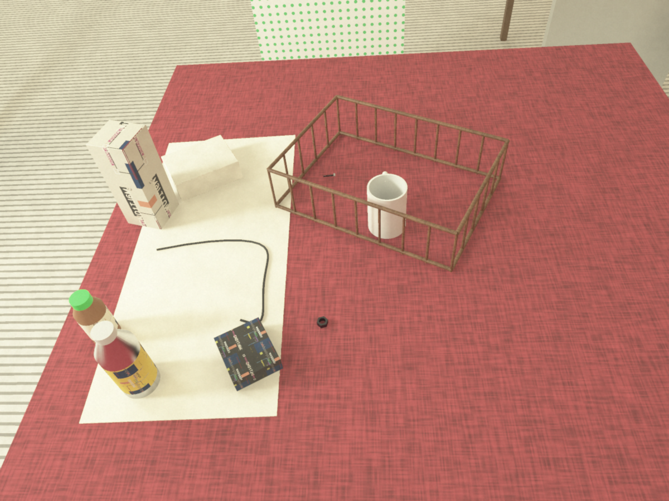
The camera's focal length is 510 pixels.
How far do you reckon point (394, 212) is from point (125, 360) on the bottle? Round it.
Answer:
The straight-line distance between point (125, 360) on the bottle and point (394, 212) is 46 centimeters.
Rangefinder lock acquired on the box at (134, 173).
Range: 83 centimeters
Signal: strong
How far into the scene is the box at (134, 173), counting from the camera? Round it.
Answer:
Relative to the camera, the box at (134, 173) sits at a depth of 83 centimeters.
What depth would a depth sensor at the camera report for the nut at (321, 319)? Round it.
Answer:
Along the camera's viewing axis, the nut at (321, 319) is 78 centimeters out.
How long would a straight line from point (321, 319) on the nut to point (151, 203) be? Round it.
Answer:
The segment joining point (321, 319) on the nut and point (151, 203) has a length of 37 centimeters.
